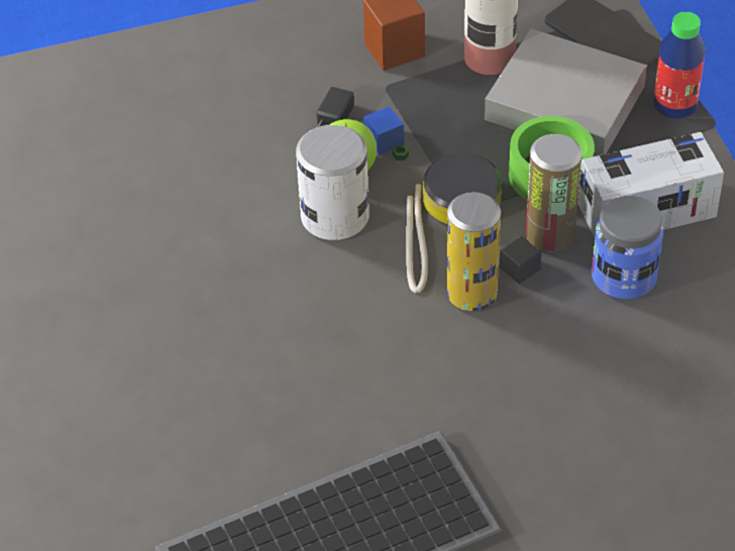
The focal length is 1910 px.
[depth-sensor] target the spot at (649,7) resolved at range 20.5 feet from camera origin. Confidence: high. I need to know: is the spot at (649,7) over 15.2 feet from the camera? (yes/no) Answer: Yes
